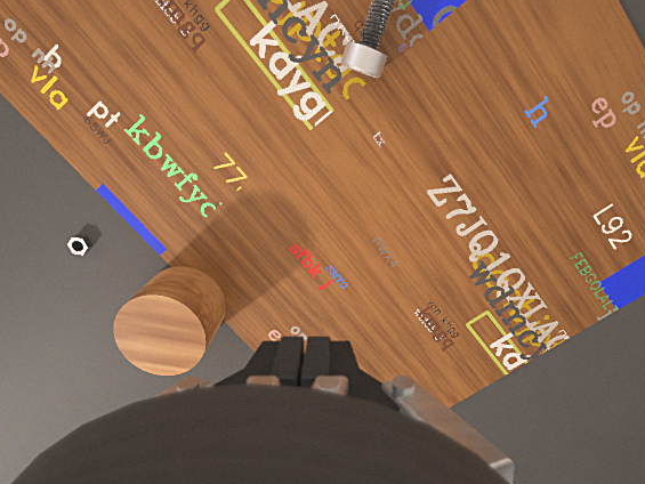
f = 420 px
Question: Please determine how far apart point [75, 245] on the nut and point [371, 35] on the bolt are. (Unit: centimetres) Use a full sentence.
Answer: In the real scene, point [75, 245] on the nut and point [371, 35] on the bolt are separated by 19cm, point to point.

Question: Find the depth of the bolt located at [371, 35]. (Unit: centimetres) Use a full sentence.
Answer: The distance from the camera to the bolt located at [371, 35] is 17.9cm.

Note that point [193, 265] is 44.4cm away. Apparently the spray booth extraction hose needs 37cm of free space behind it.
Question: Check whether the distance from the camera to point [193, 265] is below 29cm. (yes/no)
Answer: no

